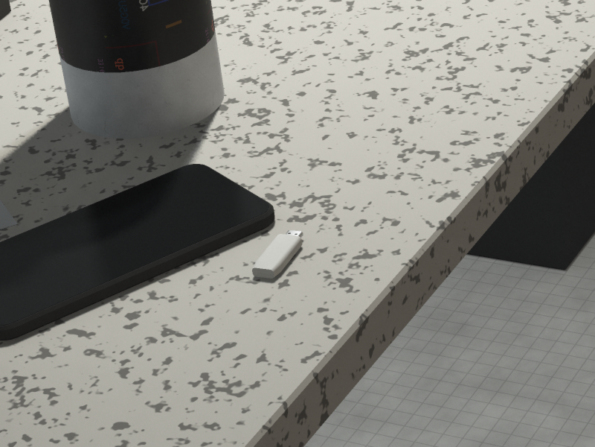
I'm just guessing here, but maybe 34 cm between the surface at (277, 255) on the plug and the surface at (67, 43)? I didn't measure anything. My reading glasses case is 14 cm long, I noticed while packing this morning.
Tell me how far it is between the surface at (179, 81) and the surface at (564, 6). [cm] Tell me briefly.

Just about 24.8 cm.

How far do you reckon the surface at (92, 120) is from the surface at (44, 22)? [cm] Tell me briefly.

roughly 17.6 cm

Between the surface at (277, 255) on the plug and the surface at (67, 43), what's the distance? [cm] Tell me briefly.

Straight line: 20.9 cm.

